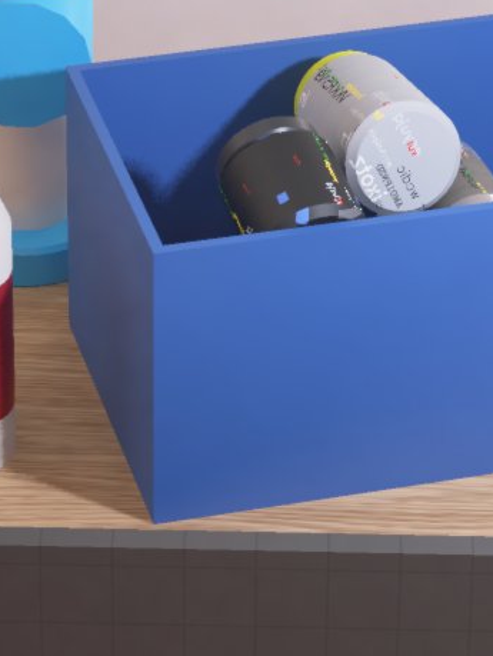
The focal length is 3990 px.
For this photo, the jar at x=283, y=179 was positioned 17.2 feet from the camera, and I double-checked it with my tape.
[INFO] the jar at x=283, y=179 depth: 17.2 feet
